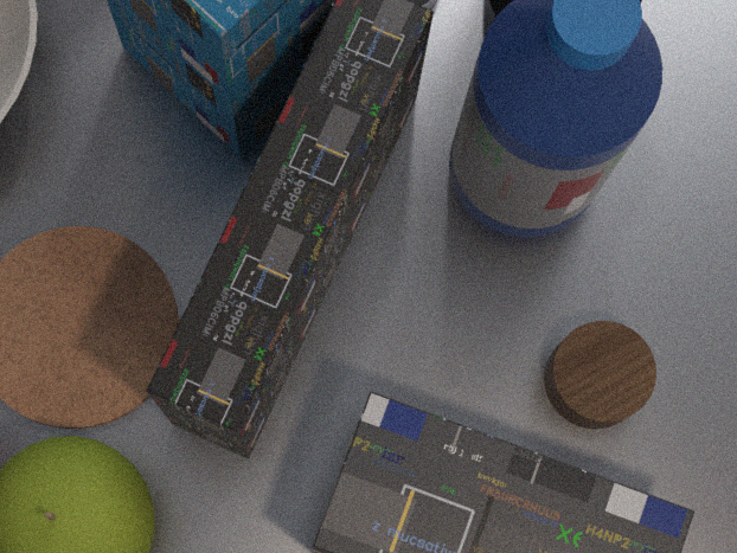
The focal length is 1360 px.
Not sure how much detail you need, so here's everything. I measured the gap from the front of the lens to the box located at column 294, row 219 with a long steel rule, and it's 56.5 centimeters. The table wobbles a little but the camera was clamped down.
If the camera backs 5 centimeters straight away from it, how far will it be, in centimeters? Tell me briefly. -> Going by the figure you gave, it's 61.5 centimeters.
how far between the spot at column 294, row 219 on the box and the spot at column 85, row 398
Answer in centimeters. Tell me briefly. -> I get 15.5 centimeters.
